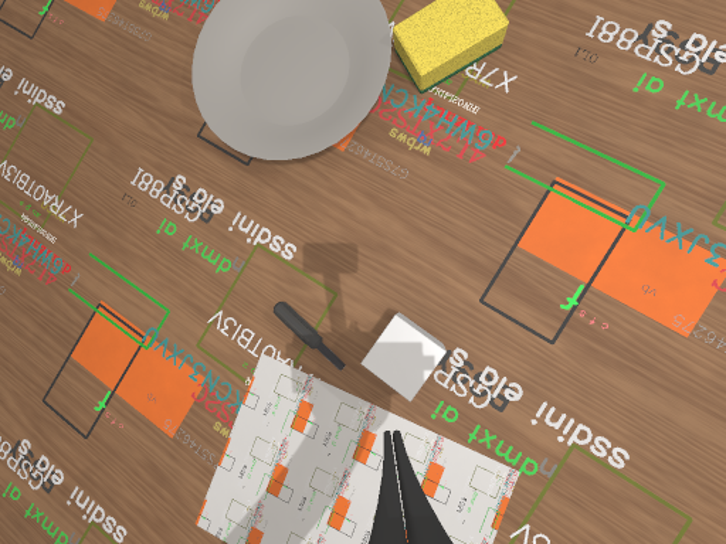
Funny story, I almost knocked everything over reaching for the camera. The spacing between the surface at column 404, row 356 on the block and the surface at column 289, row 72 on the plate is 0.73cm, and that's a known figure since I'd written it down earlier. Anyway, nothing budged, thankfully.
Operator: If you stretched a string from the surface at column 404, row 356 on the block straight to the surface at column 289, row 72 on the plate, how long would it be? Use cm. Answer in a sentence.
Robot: Roughly 35.3cm. The 0.73cm figure must have the wrong number or unit.
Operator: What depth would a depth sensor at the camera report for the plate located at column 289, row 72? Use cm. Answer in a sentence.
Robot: It's 41.4cm away.
